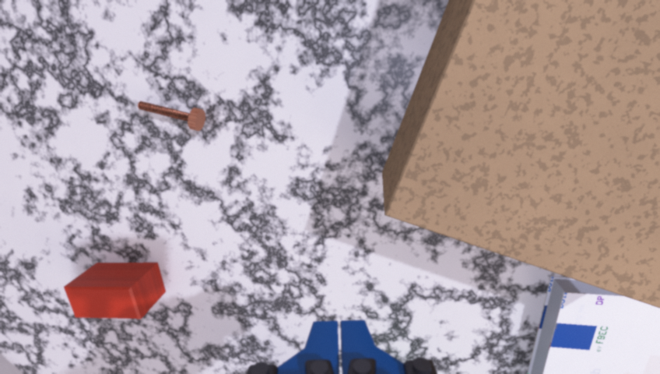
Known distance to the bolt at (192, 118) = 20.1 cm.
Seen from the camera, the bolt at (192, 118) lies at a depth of 20.1 cm.
